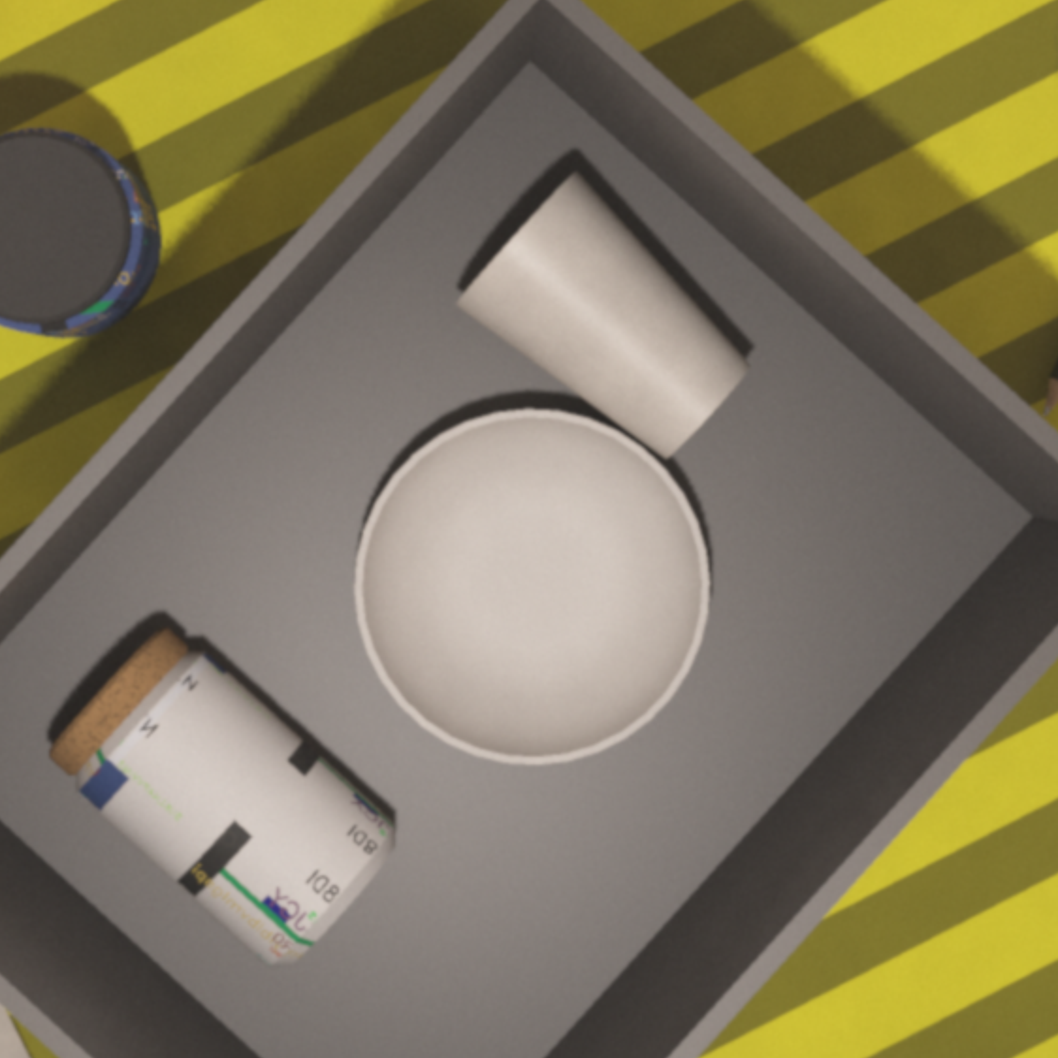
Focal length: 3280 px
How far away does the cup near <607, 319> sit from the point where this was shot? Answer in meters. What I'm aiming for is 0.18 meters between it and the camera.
1.31

